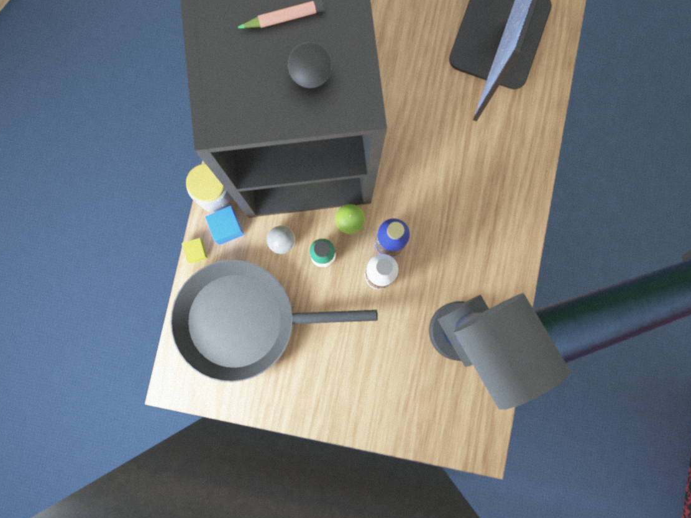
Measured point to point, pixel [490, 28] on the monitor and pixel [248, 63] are 72.2cm apart.
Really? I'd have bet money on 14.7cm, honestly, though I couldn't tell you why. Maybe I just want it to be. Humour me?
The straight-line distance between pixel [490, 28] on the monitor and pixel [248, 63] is 72.2cm.
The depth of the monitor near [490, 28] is 141.9cm.
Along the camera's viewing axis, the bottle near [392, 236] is 121.5cm out.
